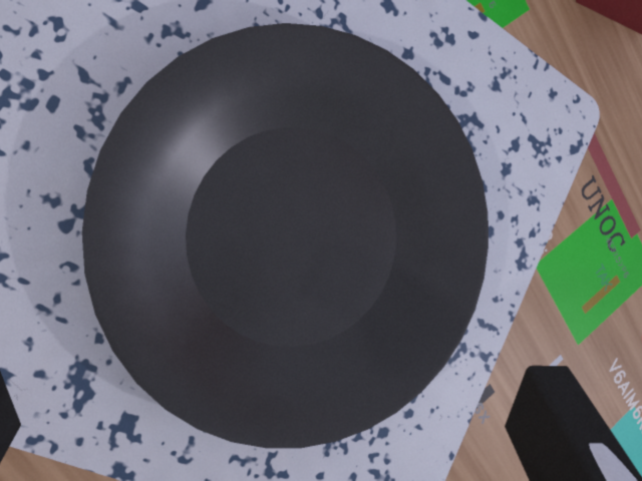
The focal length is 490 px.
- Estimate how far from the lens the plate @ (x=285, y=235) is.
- 8.6 in
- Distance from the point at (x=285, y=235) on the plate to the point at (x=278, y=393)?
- 2.7 in
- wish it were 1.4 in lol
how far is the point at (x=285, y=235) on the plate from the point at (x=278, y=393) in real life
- 2.7 in
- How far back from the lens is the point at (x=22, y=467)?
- 7.5 in
